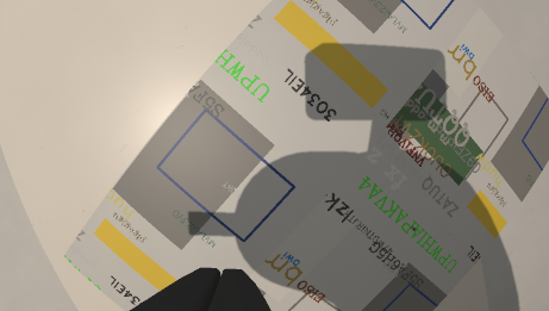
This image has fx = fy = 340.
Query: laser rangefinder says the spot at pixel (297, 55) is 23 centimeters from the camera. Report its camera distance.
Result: 23 centimeters
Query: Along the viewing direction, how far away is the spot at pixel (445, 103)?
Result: ~24 centimeters
